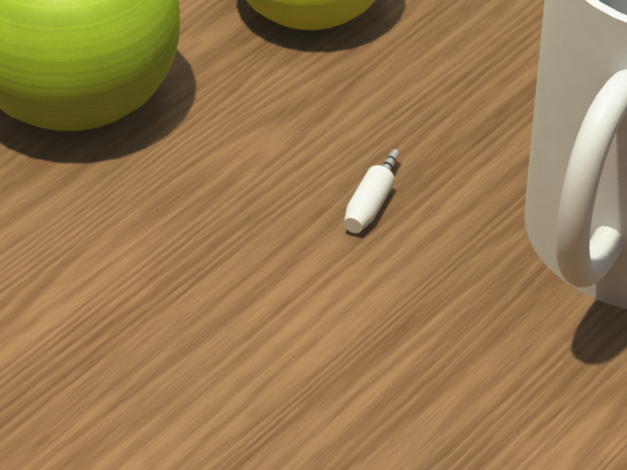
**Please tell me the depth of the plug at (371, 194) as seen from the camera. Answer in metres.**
0.692 meters.

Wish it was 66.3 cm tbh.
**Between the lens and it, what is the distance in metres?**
0.692 meters.

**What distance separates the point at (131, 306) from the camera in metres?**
0.666 meters.

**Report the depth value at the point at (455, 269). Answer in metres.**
0.679 meters.

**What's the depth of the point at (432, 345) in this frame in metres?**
0.654 meters.

